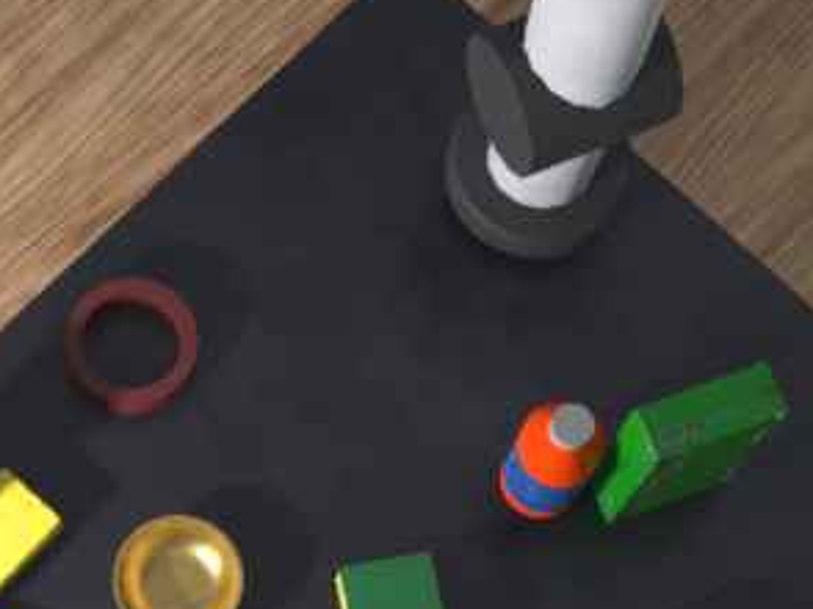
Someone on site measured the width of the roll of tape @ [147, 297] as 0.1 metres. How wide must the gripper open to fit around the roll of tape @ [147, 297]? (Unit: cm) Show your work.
True size ≈ 10.0 cm (from the question)
Answer: 10.0 cm
